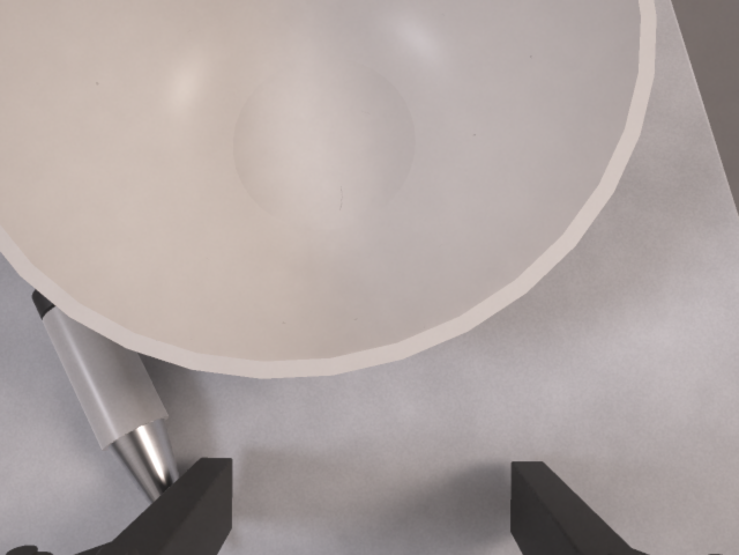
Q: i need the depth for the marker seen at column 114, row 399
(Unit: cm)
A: Approximately 14.2 cm
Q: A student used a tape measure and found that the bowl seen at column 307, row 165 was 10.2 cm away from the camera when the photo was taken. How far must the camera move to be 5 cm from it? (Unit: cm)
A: 5.2 cm
